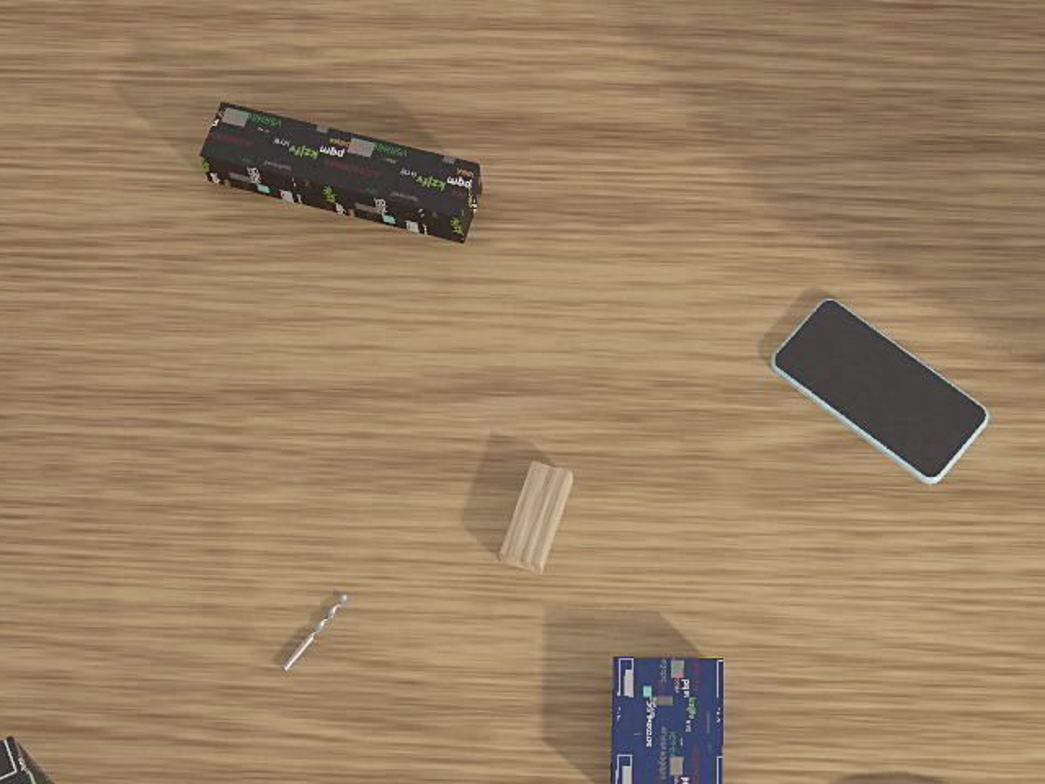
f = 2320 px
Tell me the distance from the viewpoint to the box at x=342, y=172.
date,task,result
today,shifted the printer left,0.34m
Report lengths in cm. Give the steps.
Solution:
True size ≈ 5.7 cm
Endpoints: (331, 211), (350, 133)
Apparent size = √((350 − 331)² + (211 − 133)²) = 80 px
Depth = focal length × true size ÷ apparent size = 2320 × 5.7 ÷ 80 = 165.3 cm
